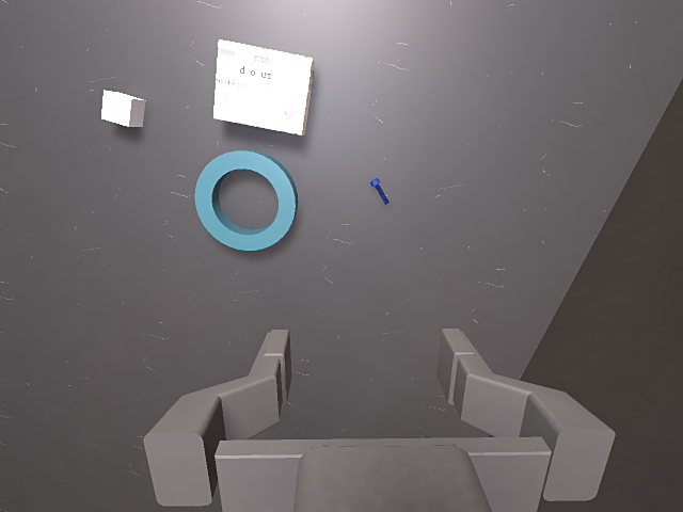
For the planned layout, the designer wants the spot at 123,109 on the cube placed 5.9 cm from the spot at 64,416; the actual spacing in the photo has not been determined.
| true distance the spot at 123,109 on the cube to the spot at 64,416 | 46.4 cm |
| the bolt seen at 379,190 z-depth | 43.4 cm |
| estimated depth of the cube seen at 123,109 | 38.9 cm |
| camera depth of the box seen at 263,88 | 37.6 cm |
